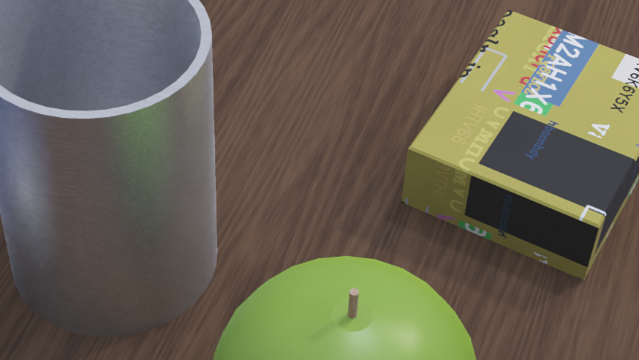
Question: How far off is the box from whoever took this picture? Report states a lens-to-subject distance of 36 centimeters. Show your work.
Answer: Depth = 36.0 cm (from the question)
Answer: 36.0 cm
